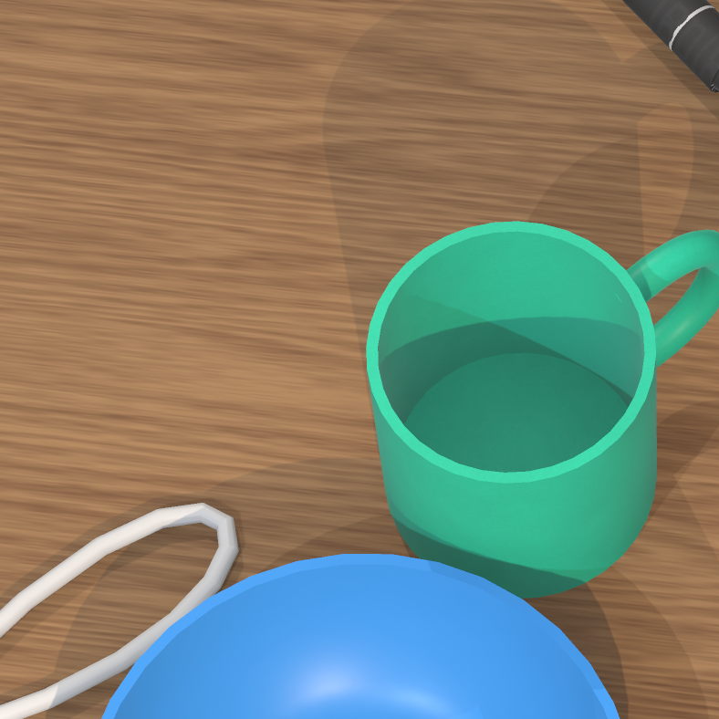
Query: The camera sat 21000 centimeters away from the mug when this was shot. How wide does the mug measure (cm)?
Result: 7.9 centimeters
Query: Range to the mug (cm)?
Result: About 118.1 centimeters, going by the photo. Is 21000 centimeters a typo?
